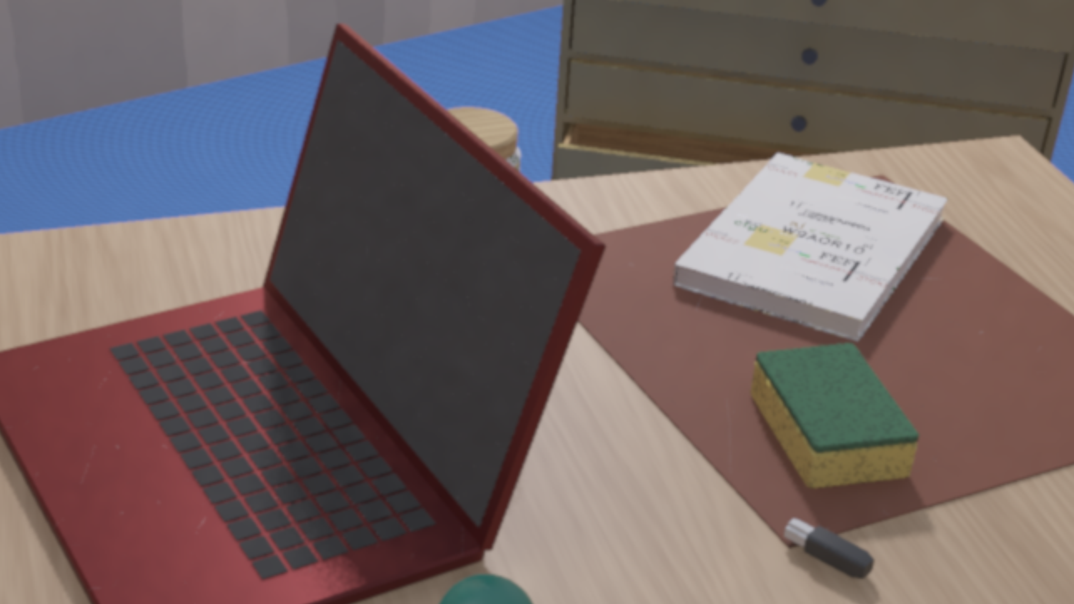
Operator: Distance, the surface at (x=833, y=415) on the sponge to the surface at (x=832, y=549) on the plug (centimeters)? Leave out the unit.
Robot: 10.9
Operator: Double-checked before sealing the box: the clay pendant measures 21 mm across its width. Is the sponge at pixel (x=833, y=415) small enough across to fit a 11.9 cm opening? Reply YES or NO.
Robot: YES.
